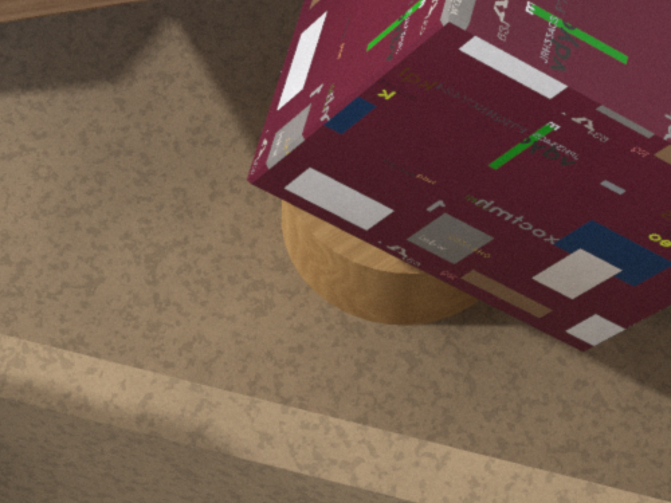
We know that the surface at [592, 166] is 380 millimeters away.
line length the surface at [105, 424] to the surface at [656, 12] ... 111 millimeters
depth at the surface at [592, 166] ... 380 millimeters
